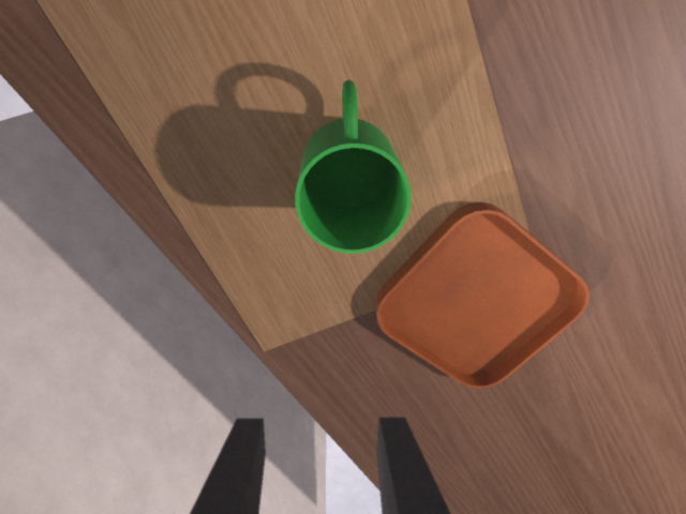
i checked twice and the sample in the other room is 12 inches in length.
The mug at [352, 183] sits 17 inches from the camera.
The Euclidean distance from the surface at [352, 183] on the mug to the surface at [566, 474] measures 20 inches.
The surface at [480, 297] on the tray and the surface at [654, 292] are 7 inches apart.
